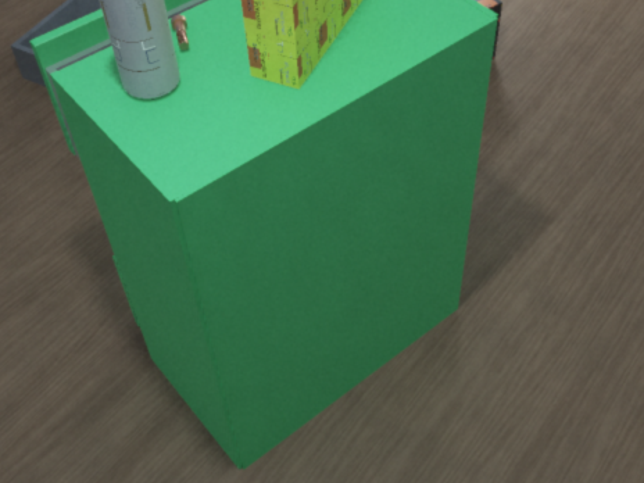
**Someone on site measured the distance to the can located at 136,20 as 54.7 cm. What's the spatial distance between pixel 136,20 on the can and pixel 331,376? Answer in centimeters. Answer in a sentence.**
I get 41.8 cm.

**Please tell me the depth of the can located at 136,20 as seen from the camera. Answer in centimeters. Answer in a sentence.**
That's given as 54.7 cm.

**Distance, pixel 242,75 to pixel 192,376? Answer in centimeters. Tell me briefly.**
Straight line: 30.1 cm.

